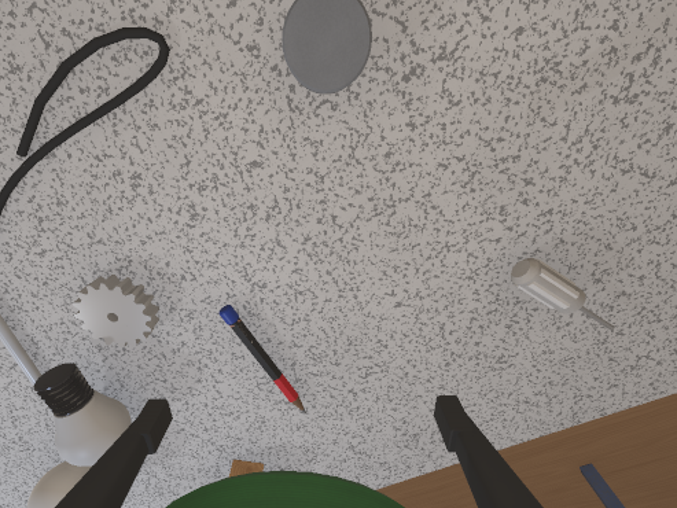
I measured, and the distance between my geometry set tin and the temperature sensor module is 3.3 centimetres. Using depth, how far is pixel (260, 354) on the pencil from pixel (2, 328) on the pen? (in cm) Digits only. 17.8
